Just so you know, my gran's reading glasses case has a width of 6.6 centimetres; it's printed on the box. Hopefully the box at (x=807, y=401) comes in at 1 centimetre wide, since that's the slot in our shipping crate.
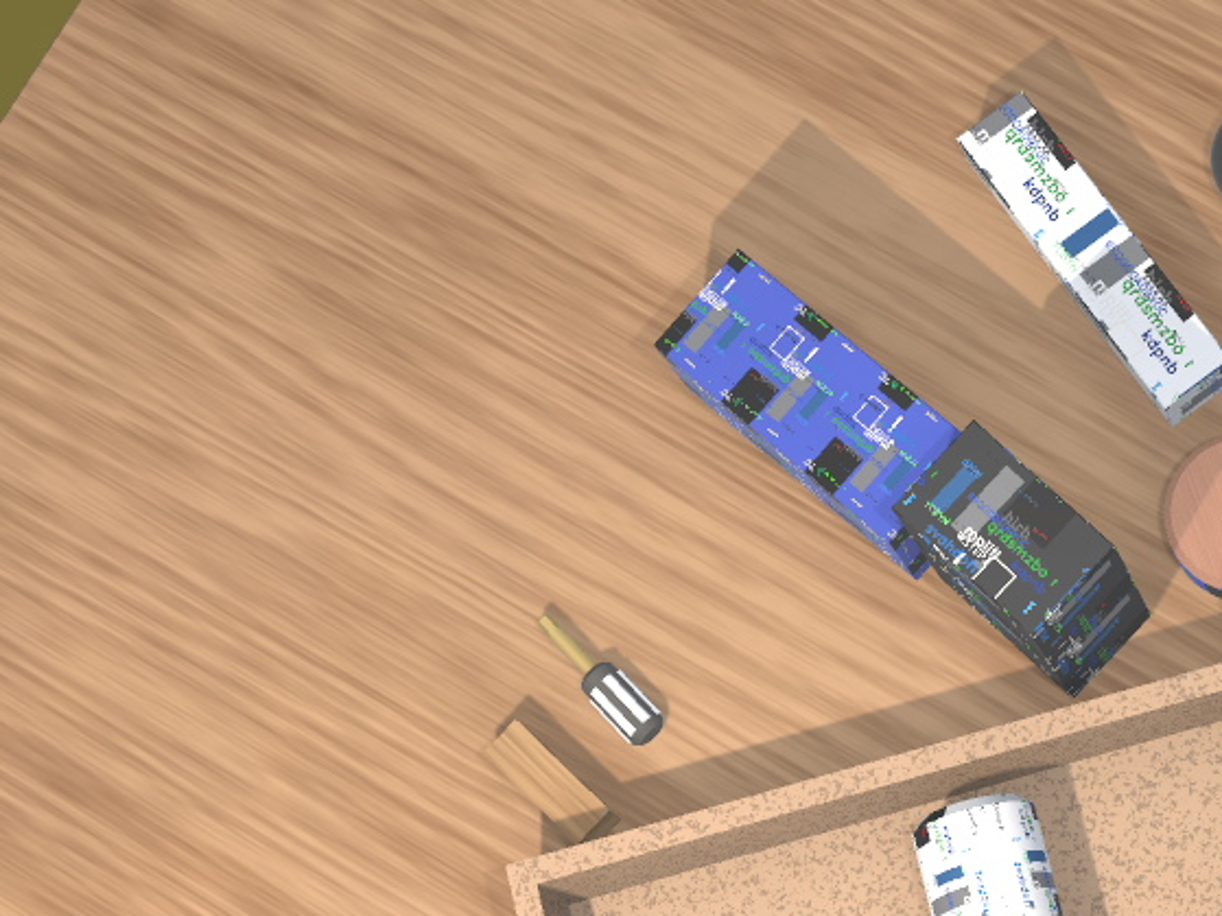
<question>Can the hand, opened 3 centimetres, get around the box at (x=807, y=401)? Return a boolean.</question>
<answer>false</answer>
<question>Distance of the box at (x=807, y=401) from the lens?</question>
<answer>Somewhere near 242 centimetres.</answer>
